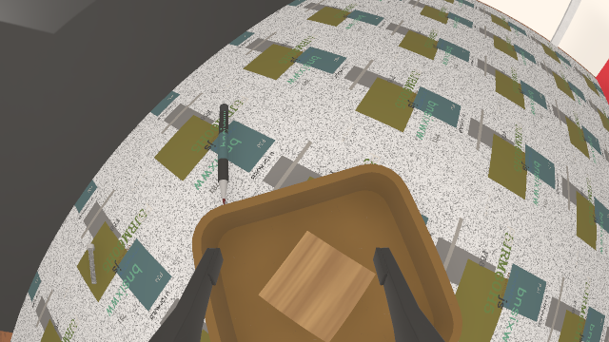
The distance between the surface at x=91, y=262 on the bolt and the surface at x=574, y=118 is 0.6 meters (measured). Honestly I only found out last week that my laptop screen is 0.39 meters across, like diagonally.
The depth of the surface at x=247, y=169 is 0.19 meters.
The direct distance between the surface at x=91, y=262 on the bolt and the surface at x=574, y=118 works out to 0.6 meters.
